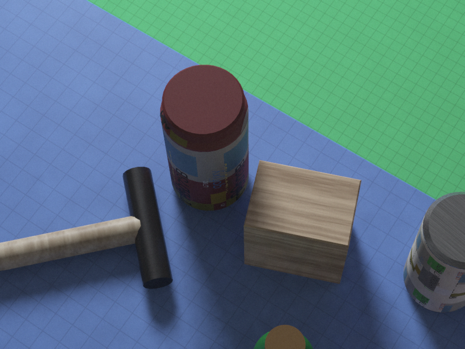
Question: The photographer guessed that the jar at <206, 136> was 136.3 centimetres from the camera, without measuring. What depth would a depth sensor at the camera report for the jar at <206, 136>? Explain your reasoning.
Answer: Physical size ~ 7.1 cm
Edge pixels: (164, 137), (248, 137)
Size in the image = 248 - 164 = 84 px
Focal length ~ 1020 px
Depth = focal length * physical size / size in the image = 1020 * 7.1 / 84 = 86.2 cm
